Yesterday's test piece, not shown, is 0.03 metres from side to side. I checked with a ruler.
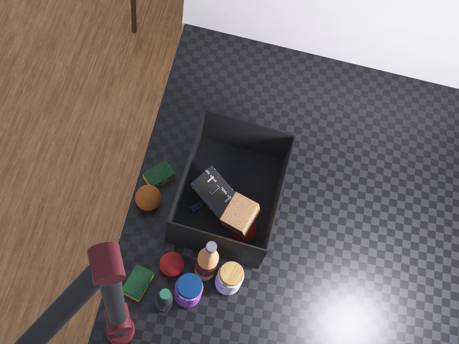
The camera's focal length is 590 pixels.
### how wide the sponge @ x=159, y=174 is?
0.06 metres.

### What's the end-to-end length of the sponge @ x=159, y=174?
0.09 metres.

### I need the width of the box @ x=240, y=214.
0.09 metres.

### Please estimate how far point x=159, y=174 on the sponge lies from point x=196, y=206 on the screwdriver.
0.16 metres.

